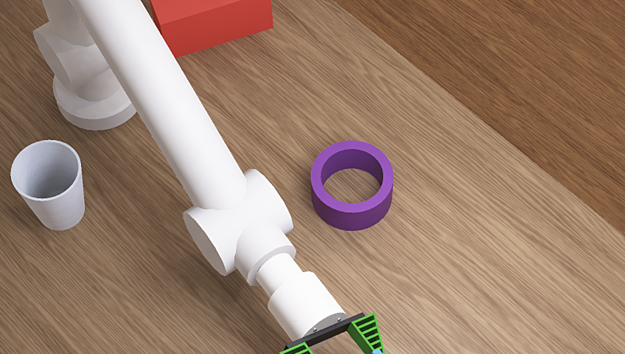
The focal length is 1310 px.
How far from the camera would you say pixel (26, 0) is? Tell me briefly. About 179 cm.
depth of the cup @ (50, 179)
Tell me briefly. Roughly 162 cm.
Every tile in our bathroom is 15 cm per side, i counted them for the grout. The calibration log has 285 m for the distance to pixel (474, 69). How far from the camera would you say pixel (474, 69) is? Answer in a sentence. I think there's been a mix-up: it looks like 285 cm, not 285 m.
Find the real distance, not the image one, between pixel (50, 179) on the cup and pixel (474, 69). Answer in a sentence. It's about 143 cm.
